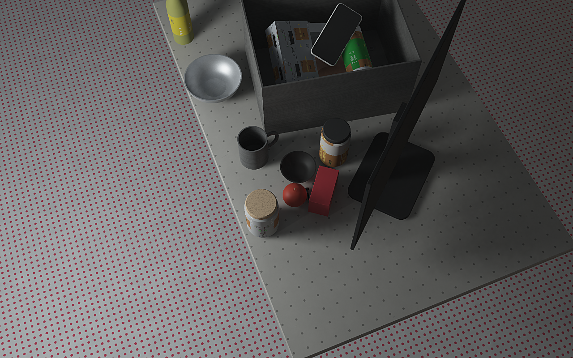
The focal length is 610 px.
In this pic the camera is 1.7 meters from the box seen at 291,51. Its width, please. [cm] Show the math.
Distance = 170.0 cm (given)
Edge pixels: (270, 54), (312, 45)
Apparent size = √((312 − 270)² + (54 − 45)²) = 43 px
Physical size = distance × apparent size ÷ focal length = 170.0 × 43 ÷ 610 = 12.0 cm
